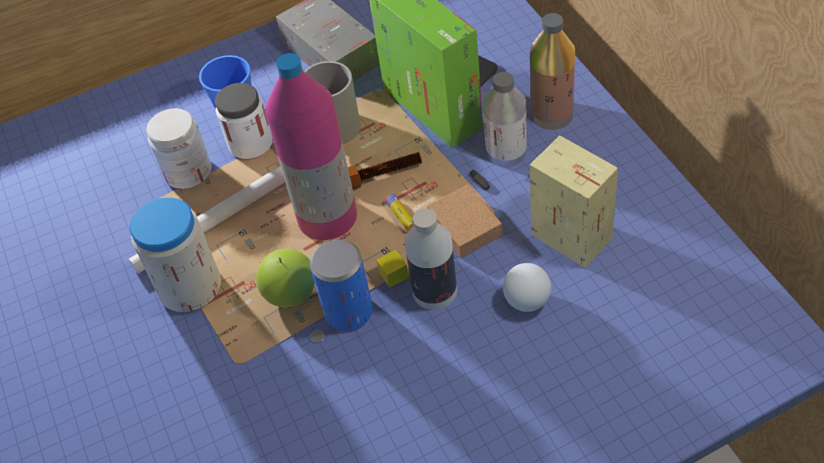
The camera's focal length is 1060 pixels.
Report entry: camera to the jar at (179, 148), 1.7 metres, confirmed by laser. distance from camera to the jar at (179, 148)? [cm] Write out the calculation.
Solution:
Distance from the camera = 170.0 cm (your figure)
There's nothing to calculate: the depth is 170.0 cm.
